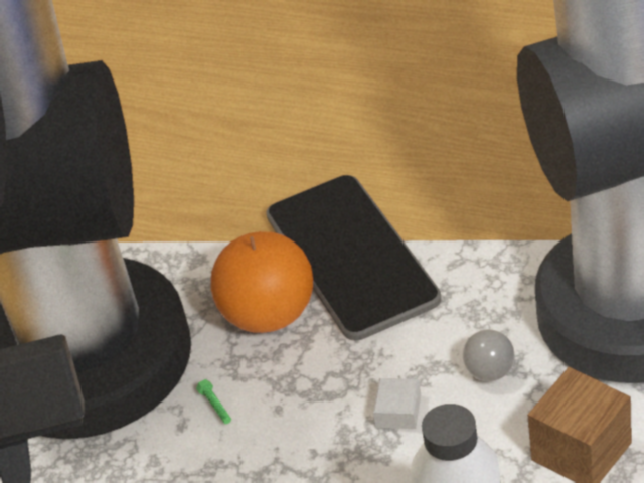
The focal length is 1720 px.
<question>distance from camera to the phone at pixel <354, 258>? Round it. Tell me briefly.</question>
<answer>Depth: 48 inches.</answer>
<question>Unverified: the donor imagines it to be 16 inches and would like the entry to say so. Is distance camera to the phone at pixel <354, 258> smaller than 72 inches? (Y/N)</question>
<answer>Y</answer>
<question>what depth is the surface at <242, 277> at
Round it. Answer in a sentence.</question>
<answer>I'd say 45 inches.</answer>
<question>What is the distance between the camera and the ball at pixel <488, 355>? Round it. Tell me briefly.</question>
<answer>Close to 43 inches.</answer>
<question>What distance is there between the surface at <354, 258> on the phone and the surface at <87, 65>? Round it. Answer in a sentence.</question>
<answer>My estimate is 10 inches.</answer>
